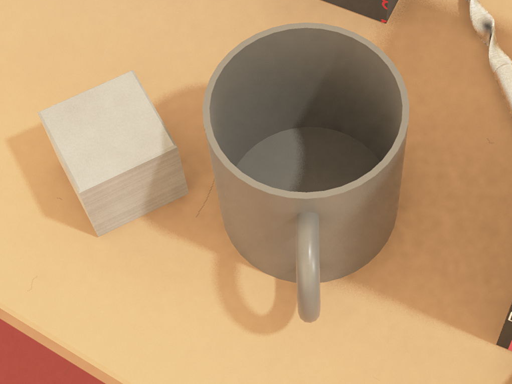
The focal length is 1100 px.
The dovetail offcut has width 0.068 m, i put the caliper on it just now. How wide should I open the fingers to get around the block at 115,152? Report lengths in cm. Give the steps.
Distance: about 51.6 cm
Edges: (66, 175), (165, 127)
Size in pixels = sqrt((165 - 66)^2 + (175 - 127)^2) = 110 px
Actual size = distance * size in pixels / focal length = 51.6 * 110 / 1100 = 5.2 cm
